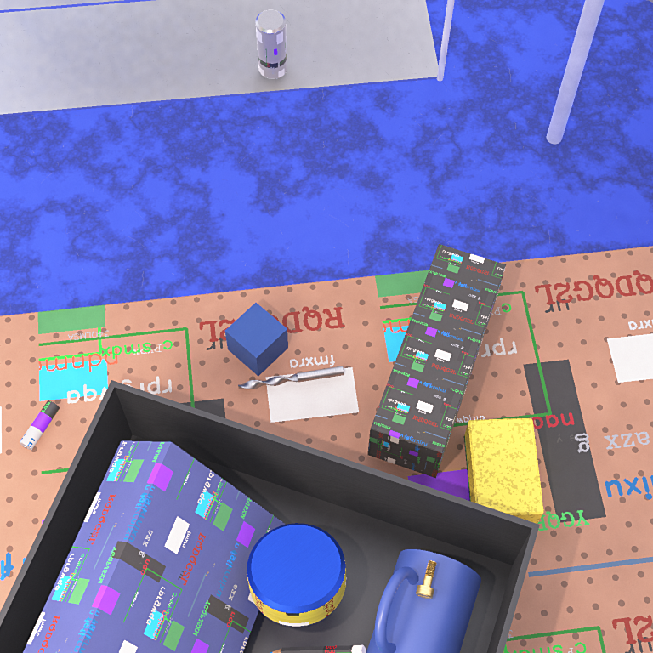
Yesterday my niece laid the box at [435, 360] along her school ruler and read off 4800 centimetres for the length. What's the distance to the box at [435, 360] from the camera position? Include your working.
4800 centimetres can't be right, so I'll go by the picture.
Actual size ≈ 22.4 cm
Edges: (399, 465), (470, 253)
Size in pixels = √((470 - 399)² + (465 - 253)²) = 224 px
Focal length ≈ 1200 px
Distance from the camera = focal length · actual size / size in pixels = 1200 · 22.4 / 224 = 120.0 cm
